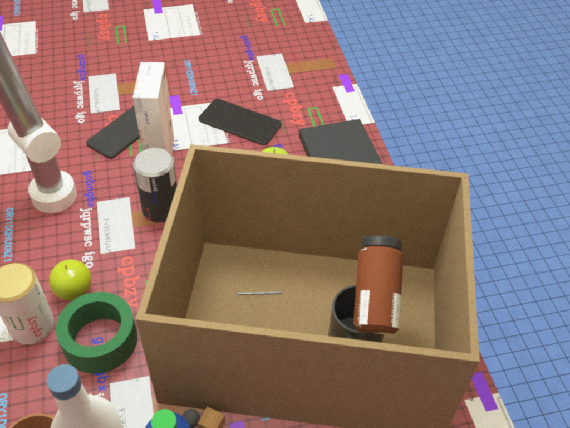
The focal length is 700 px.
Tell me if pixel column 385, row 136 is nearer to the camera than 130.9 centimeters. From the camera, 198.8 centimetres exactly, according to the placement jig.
No.
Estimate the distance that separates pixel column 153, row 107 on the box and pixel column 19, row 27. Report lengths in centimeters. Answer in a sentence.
Measured point to point, pixel column 153, row 107 on the box and pixel column 19, row 27 are 50.2 centimeters apart.
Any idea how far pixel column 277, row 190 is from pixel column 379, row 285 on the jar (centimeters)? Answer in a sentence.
Going straight from pixel column 379, row 285 on the jar to pixel column 277, row 190 covers 19 centimeters.
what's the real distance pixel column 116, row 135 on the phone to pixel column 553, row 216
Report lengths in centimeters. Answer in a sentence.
The Euclidean distance from pixel column 116, row 135 on the phone to pixel column 553, row 216 measures 119.5 centimeters.
